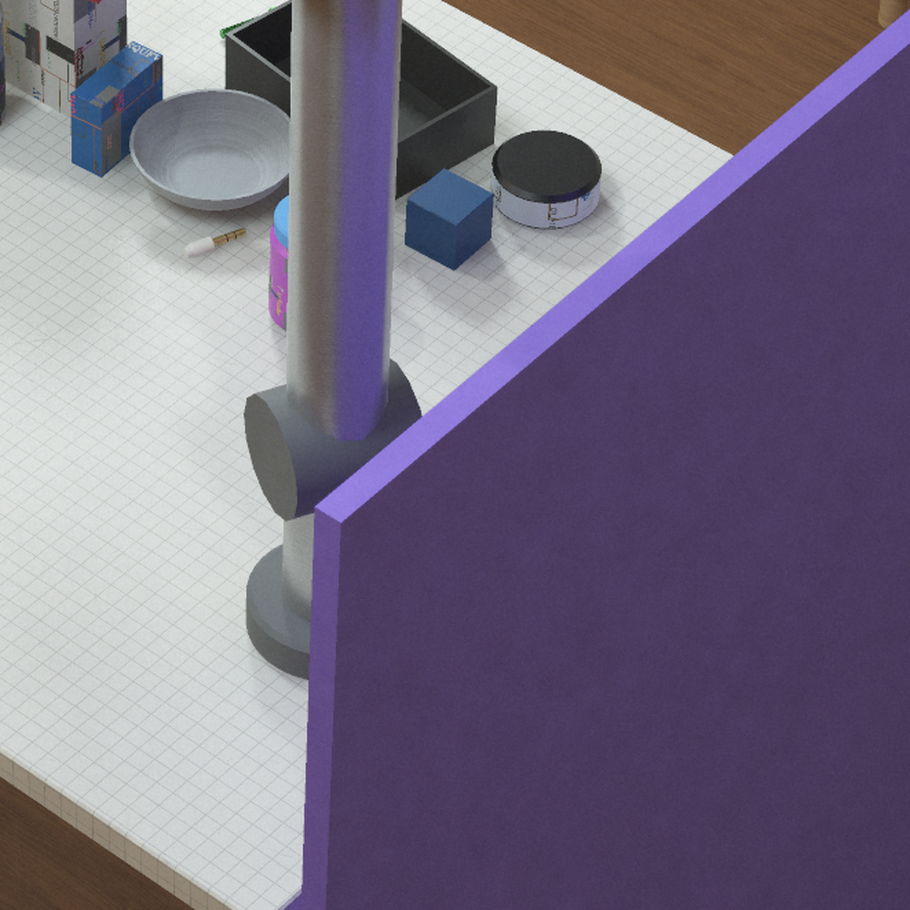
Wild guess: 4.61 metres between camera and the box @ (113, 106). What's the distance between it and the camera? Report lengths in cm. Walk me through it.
Actual size ≈ 10.6 cm
Edges: (74, 164), (147, 49)
Size in the image = √((147 − 74)² + (164 − 49)²) = 136 px
Focal length ≈ 4420 px
Depth = focal length × actual size ÷ size in the image = 4420 × 10.6 ÷ 136 = 344.5 cm
